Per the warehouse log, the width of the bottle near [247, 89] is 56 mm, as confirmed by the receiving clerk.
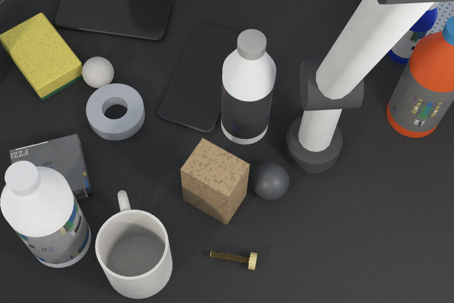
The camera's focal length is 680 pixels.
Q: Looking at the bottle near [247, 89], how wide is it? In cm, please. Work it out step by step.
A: Actual size = 5.6 cm (given)
So the width is 5.6 cm.
